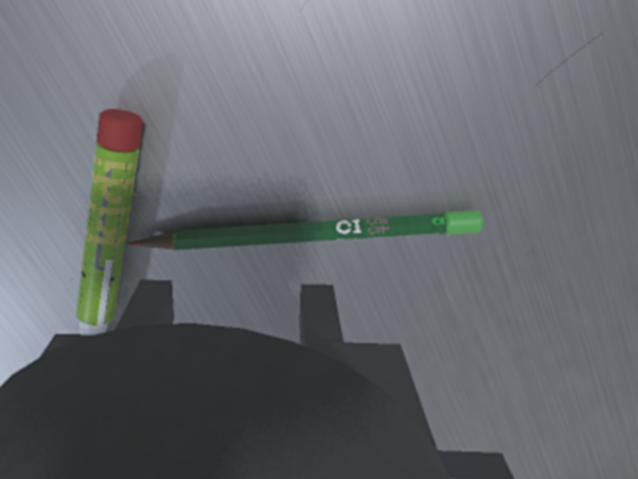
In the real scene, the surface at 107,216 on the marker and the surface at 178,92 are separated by 49 mm, point to point.
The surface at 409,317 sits 219 mm from the camera.
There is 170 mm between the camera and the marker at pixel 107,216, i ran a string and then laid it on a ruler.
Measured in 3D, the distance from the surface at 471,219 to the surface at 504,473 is 123 mm.
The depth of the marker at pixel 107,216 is 170 mm.
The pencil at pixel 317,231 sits 189 mm from the camera.
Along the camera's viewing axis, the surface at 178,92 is 168 mm out.
